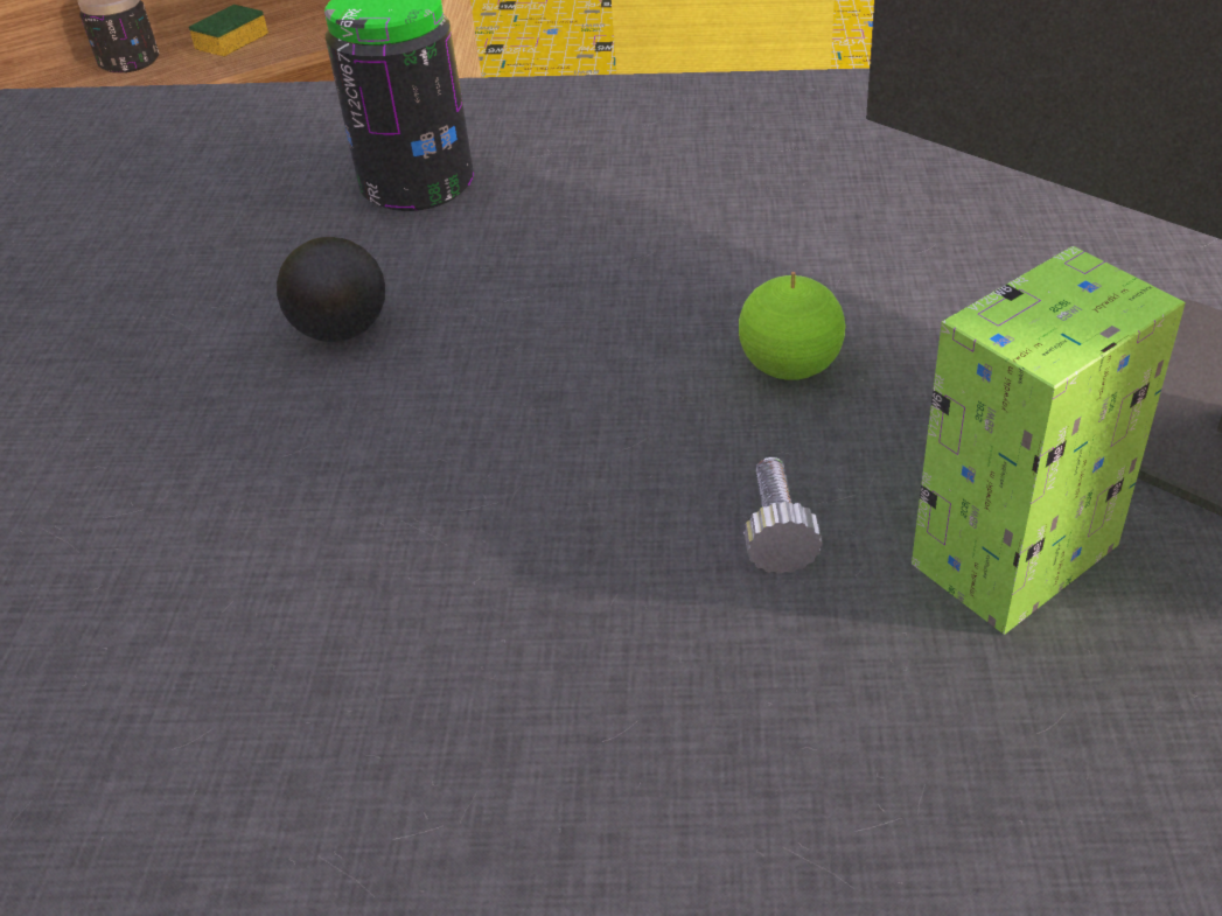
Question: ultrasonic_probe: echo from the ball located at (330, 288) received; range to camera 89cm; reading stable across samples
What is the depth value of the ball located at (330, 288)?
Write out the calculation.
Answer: Distance = 89.0 cm (given)
There's nothing to calculate: the depth is 89.0 cm.
